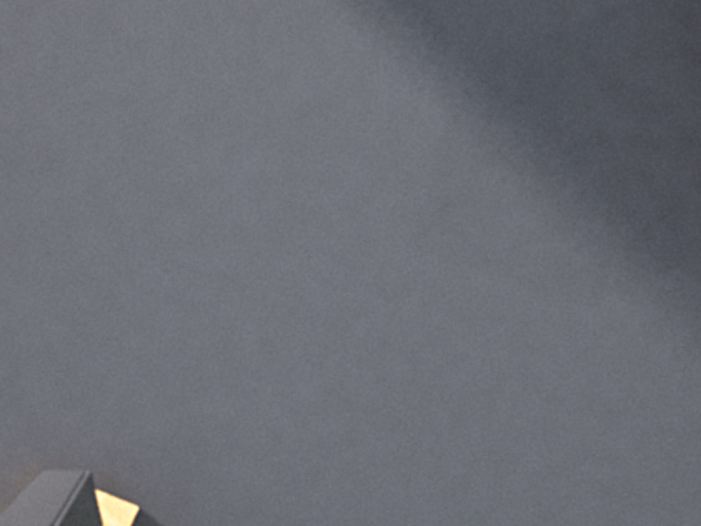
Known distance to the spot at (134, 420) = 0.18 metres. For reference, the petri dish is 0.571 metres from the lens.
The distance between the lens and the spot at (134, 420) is 0.18 metres.
